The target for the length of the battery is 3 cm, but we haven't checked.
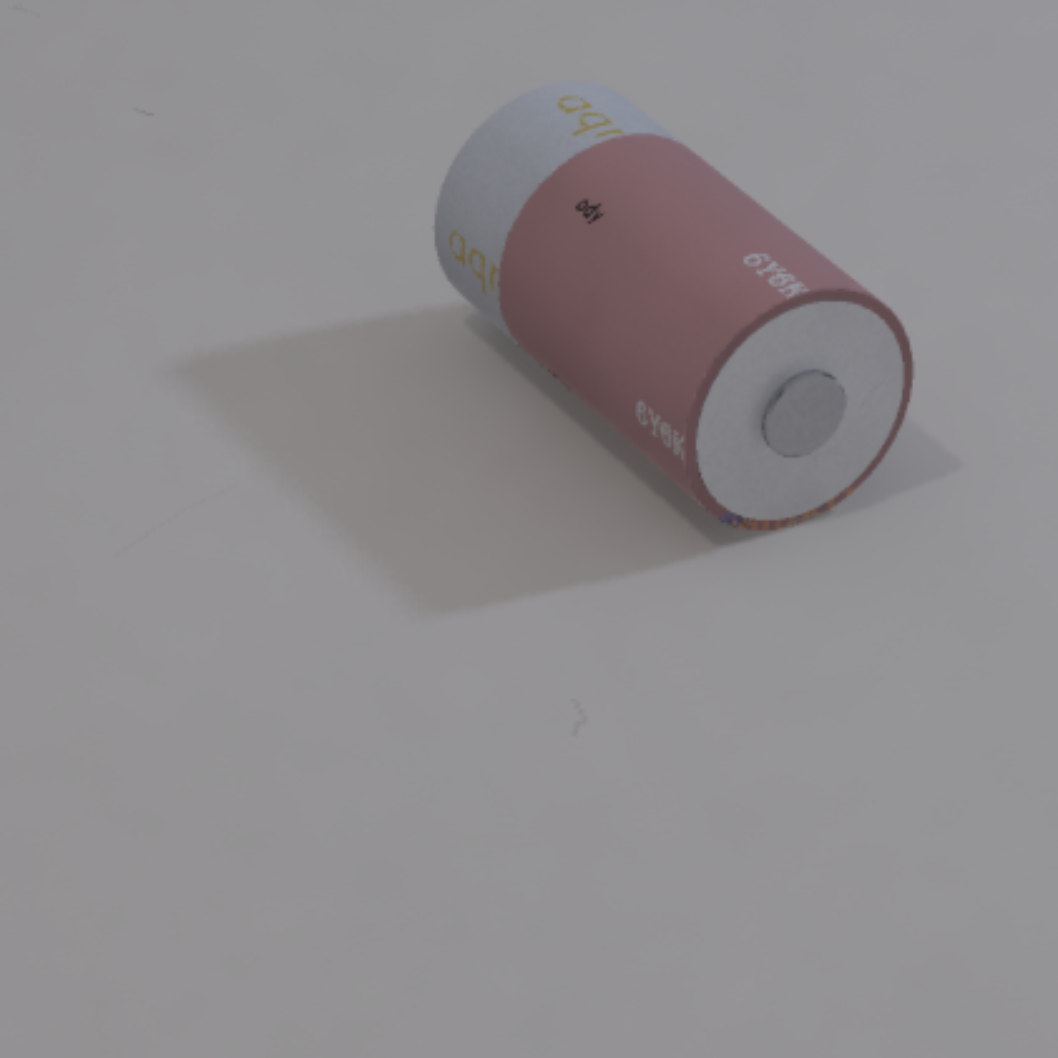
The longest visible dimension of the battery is 7 cm.
